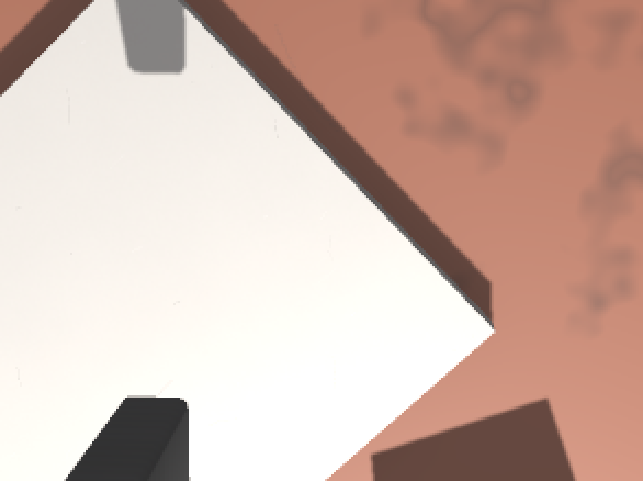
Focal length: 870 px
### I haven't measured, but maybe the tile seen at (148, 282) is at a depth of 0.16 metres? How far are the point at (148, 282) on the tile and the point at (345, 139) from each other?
The point at (148, 282) on the tile and the point at (345, 139) are 0.051 metres apart.

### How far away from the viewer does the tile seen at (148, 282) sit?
The tile seen at (148, 282) sits 0.185 metres from the camera.

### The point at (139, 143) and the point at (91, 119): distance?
Going straight from the point at (139, 143) to the point at (91, 119) covers 0.011 metres.

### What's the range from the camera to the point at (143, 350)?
In camera coordinates, the point at (143, 350) has a depth of 0.189 metres.

